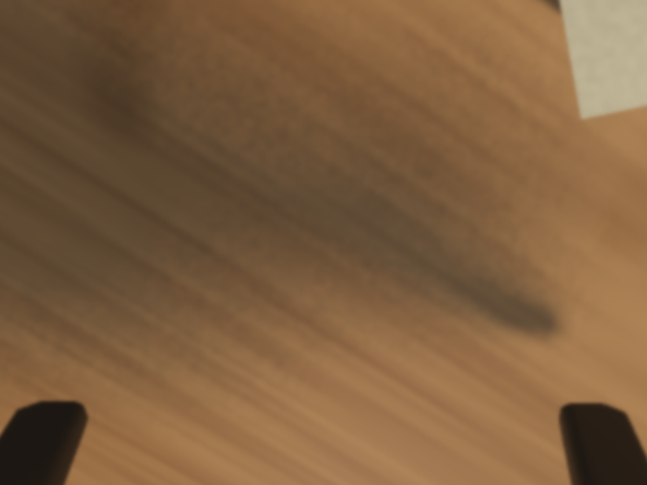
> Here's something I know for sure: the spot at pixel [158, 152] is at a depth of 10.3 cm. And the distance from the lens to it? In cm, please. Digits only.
10.3
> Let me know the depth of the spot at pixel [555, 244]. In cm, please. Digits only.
9.7
